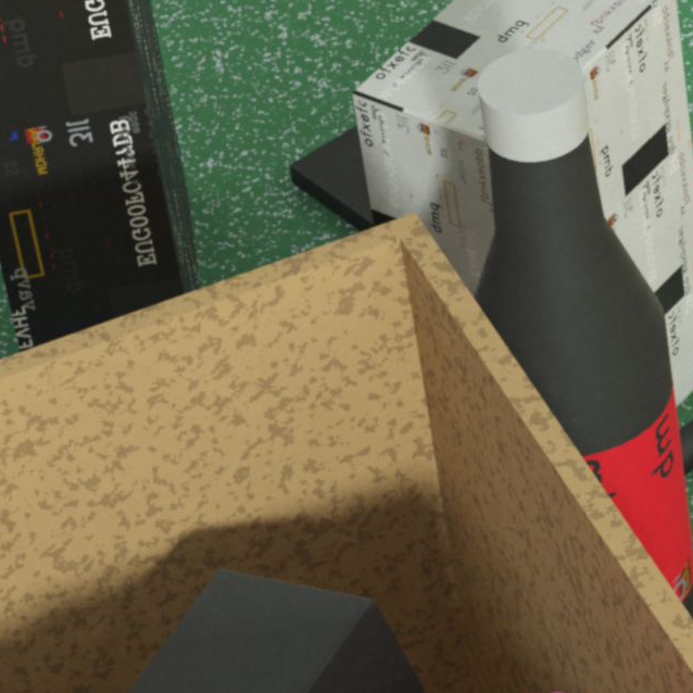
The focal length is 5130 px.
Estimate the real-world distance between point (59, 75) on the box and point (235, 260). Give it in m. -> 0.25 m
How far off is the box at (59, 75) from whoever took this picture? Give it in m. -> 1.53 m
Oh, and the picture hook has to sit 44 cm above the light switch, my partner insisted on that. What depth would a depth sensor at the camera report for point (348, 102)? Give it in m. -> 1.83 m
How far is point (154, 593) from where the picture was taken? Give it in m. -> 1.46 m
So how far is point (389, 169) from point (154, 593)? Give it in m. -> 0.19 m
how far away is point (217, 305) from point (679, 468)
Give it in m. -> 0.19 m
